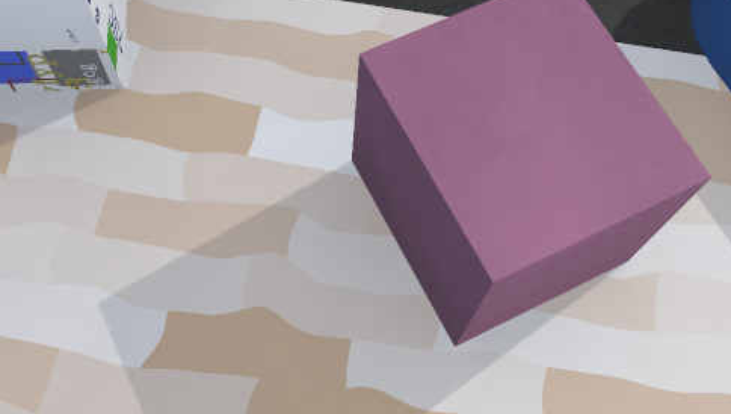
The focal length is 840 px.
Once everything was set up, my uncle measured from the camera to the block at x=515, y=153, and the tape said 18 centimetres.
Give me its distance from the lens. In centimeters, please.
The camera is 18 centimetres from the block at x=515, y=153.
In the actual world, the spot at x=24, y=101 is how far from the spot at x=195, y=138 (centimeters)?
I get 5 centimetres.
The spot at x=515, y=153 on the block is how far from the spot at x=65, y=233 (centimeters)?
Straight line: 12.2 centimetres.
